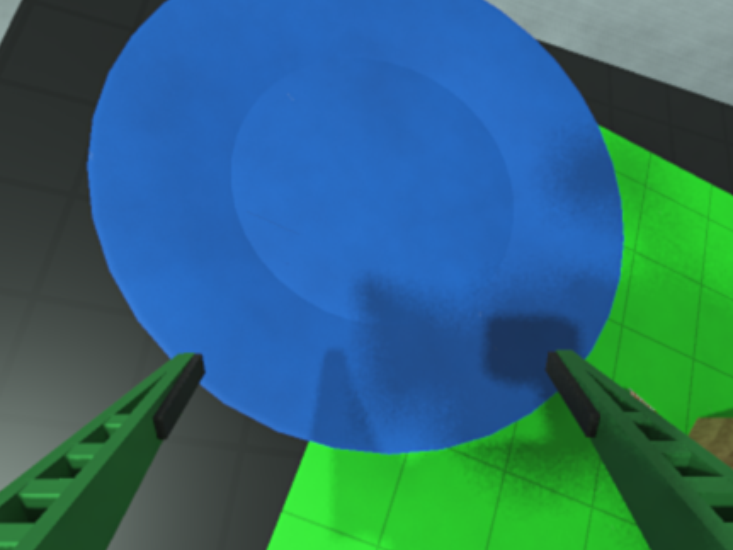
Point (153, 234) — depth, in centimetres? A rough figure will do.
19

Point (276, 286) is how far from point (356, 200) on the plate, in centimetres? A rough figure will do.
6

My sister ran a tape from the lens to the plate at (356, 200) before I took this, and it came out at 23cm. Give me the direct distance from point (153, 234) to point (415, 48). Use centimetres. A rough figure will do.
18

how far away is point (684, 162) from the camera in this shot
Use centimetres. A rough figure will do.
30

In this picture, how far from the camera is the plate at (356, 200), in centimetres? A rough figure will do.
23

